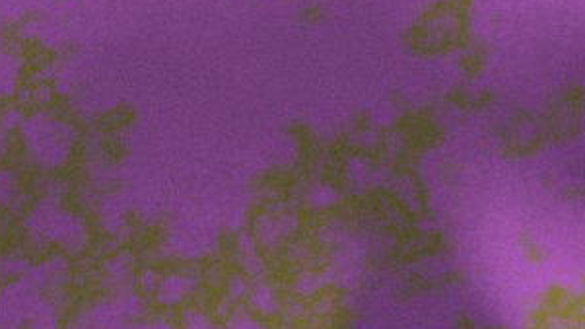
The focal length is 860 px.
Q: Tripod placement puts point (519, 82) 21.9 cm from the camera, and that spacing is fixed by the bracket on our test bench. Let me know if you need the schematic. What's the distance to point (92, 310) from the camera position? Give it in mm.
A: 212 millimetres
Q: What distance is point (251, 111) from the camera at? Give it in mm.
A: 229 millimetres
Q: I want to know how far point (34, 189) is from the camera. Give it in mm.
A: 230 millimetres
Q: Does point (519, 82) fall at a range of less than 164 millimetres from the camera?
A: no
